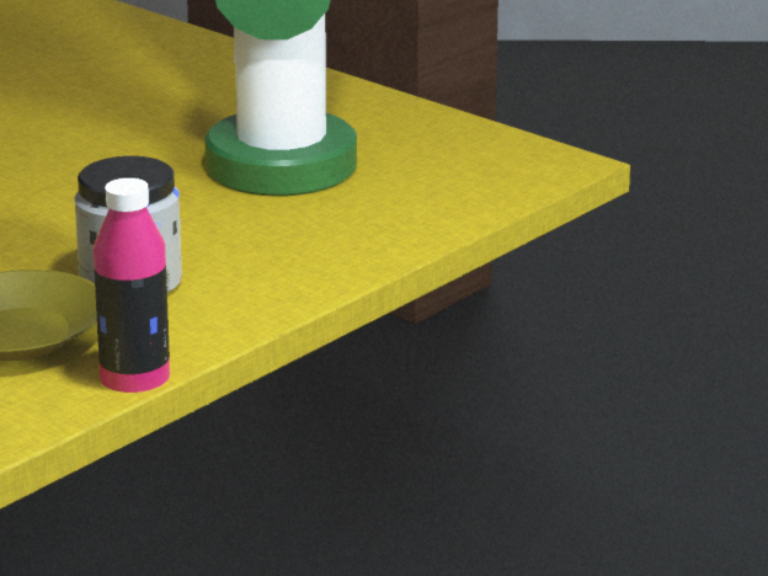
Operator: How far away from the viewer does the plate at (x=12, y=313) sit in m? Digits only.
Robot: 1.63
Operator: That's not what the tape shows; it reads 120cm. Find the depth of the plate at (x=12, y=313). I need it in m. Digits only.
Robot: 1.2
